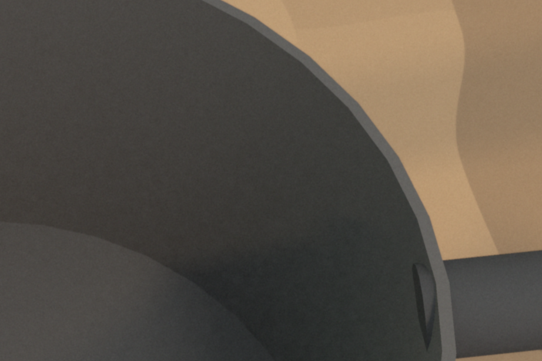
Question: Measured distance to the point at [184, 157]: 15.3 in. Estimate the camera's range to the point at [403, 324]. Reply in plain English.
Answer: It's 12.9 in away.

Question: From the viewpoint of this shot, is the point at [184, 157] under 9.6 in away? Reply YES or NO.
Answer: NO

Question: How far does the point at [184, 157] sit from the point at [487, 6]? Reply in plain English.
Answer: It comes to 6.8 in.

